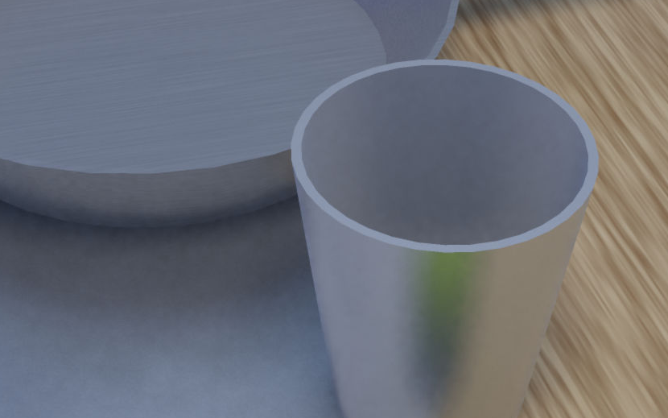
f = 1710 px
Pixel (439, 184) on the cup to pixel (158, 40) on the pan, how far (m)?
About 0.194 m
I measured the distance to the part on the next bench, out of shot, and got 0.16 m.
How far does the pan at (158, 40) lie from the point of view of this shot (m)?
About 0.701 m
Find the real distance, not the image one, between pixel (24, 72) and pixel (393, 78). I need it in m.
About 0.212 m
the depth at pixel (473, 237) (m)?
About 0.558 m
